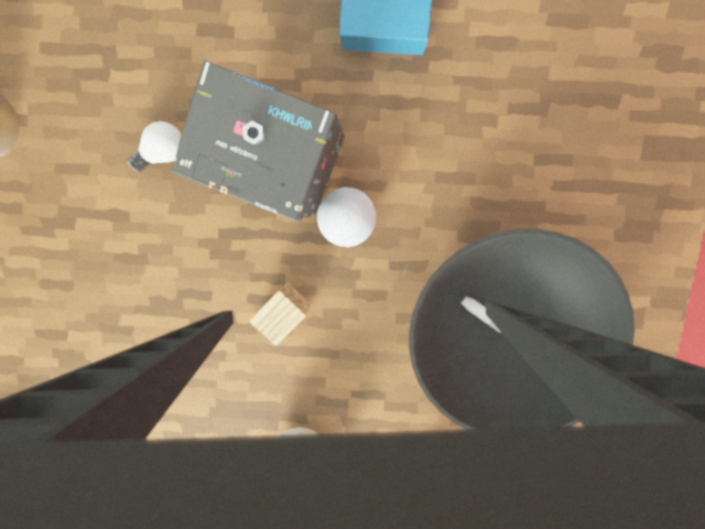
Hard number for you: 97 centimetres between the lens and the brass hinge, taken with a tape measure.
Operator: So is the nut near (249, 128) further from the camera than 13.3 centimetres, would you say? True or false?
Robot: true
